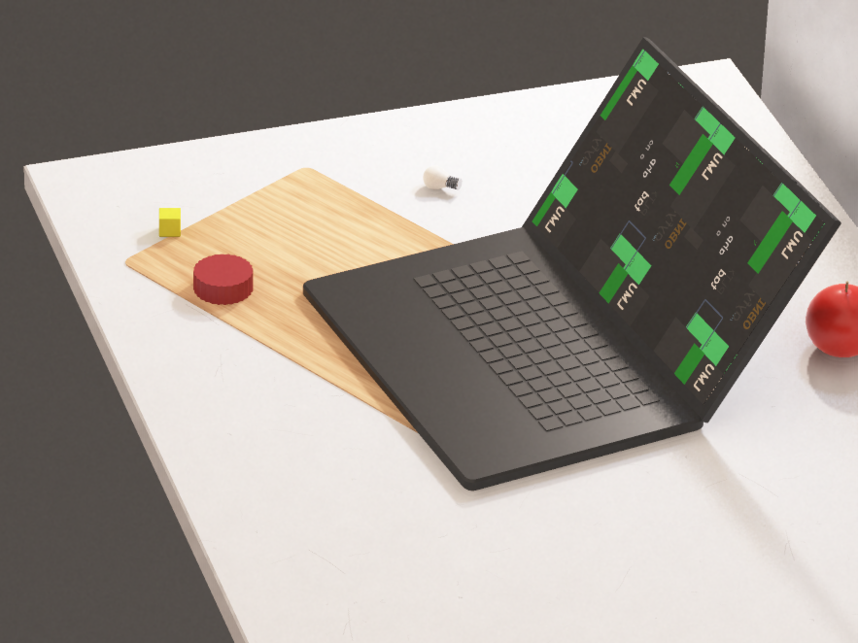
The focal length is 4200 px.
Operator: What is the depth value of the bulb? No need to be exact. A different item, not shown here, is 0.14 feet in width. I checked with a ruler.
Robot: 13 feet
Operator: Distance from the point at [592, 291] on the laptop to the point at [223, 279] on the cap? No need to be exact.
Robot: 1 foot
